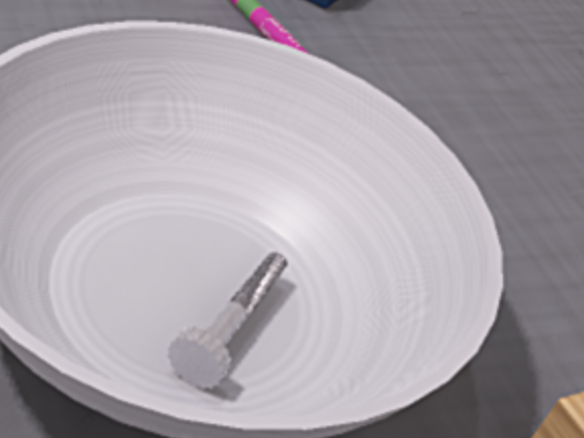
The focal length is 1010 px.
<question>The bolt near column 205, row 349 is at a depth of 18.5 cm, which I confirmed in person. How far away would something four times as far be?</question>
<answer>74 cm</answer>
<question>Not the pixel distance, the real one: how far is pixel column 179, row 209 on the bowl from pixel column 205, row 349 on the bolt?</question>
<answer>approximately 5.1 cm</answer>
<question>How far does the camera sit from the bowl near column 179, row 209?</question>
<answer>approximately 22.7 cm</answer>
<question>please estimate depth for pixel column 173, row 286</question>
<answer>approximately 21 cm</answer>
